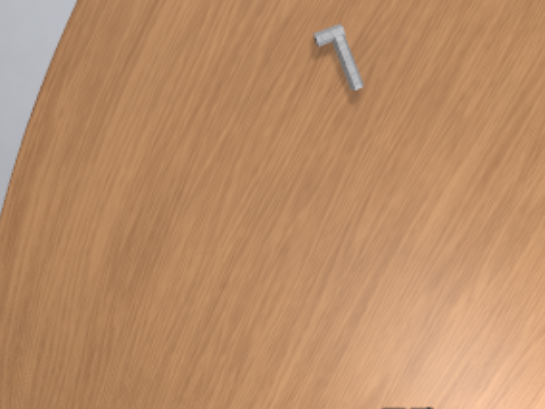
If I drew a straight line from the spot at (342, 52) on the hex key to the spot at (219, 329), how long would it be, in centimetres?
21.3 centimetres
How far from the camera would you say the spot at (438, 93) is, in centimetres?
35.7 centimetres
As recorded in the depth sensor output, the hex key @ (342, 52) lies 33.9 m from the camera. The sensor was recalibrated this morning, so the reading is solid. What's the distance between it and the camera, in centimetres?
That 33.9 m doesn't fit this picture. I'd estimate 33.9 centimetres.
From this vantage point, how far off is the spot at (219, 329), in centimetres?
39 centimetres
